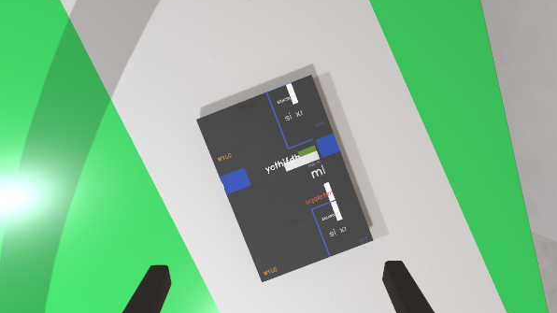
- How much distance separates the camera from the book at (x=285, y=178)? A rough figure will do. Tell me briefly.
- Roughly 31 cm from the viewpoint.
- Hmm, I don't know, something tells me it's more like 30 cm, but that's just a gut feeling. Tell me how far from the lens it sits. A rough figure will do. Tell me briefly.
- The depth is 31 cm.
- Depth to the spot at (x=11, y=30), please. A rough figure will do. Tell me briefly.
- It's 32 cm away.
